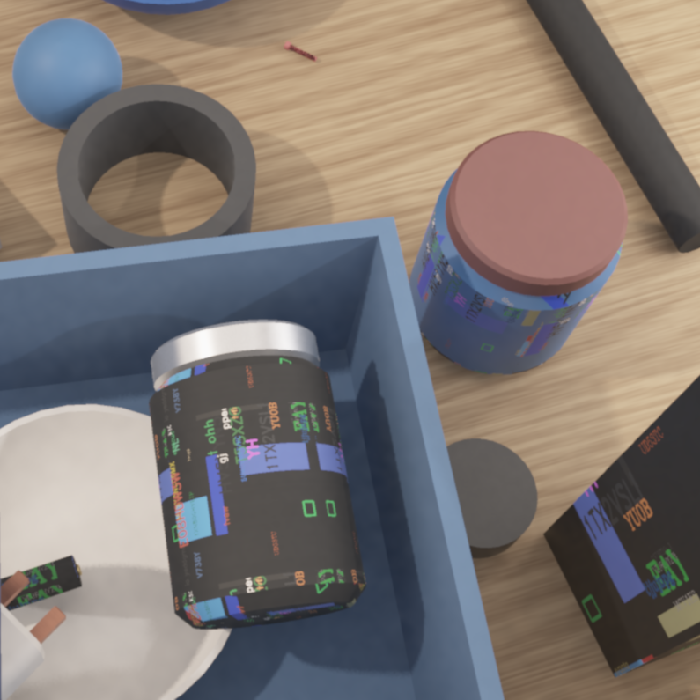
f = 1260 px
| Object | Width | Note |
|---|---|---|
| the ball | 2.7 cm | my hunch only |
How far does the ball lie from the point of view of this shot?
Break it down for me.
True size ≈ 5.4 cm
Endpoints: (21, 102), (106, 37)
Size in pixels = √((106 − 21)² + (102 − 37)²) = 107 px
Distance = focal length × true size / size in pixels = 1260 × 5.4 / 107 = 63.6 cm
